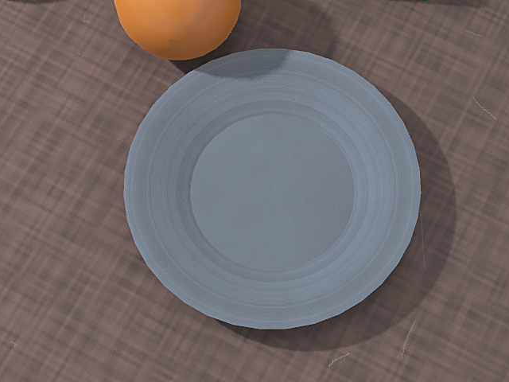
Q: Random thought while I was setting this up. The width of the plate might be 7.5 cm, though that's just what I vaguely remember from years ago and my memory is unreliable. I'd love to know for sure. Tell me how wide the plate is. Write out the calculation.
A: Depth ≈ 59.4 cm
Edge pixels: (124, 189), (420, 189)
Apparent span = 420 - 124 = 296 px
Focal length ≈ 1020 px
Real span = depth · apparent span / focal length = 59.4 · 296 / 1020 = 17.2 cm
